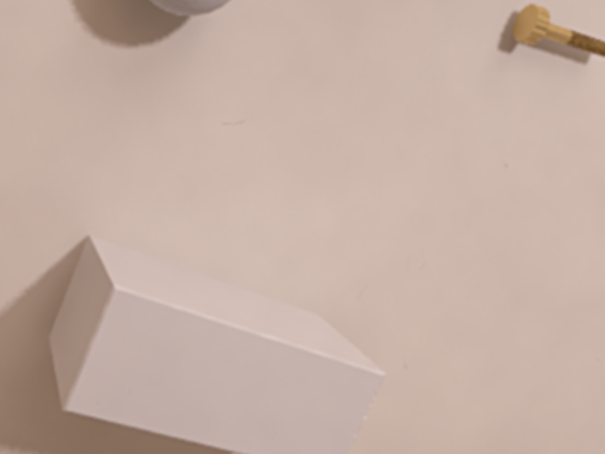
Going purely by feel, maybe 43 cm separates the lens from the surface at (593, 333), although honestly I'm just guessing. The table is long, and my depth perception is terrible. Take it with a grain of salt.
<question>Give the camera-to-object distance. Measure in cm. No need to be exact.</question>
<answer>37</answer>
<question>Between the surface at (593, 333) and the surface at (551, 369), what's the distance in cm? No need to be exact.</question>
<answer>3</answer>
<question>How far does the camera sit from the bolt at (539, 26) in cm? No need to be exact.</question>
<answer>30</answer>
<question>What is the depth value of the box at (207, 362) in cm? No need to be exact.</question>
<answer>23</answer>
